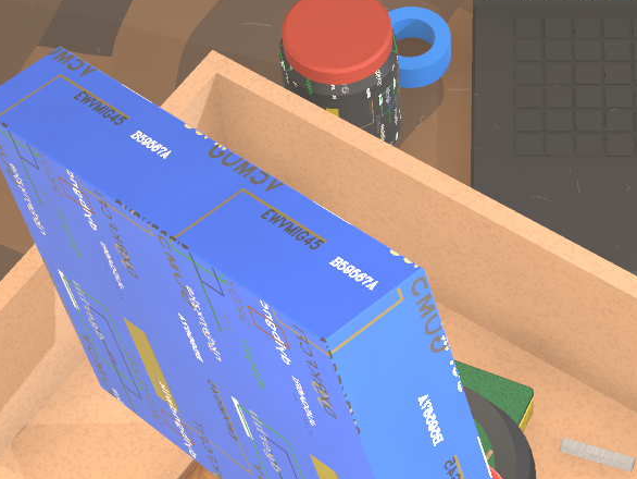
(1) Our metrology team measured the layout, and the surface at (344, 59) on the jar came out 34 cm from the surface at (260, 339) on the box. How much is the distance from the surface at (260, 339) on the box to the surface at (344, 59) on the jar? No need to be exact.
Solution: 34 cm
